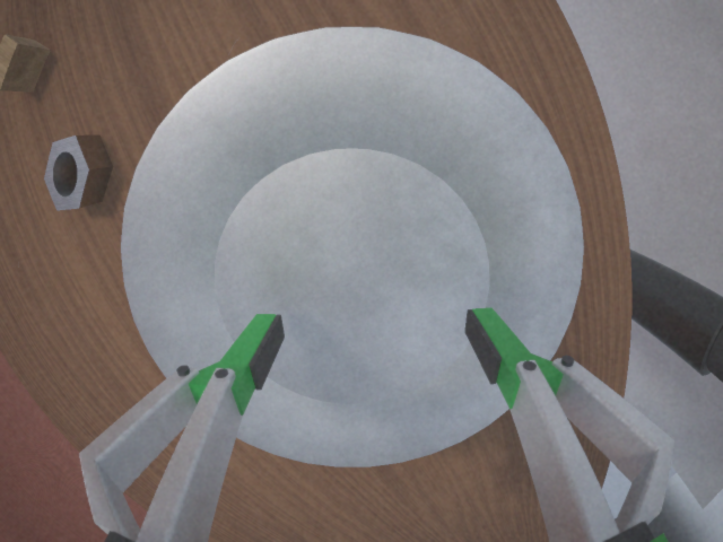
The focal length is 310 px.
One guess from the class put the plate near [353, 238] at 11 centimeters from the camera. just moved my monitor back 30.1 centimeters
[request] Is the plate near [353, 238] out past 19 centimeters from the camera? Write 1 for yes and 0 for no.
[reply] 0
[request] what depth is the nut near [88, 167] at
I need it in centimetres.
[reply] 10.8
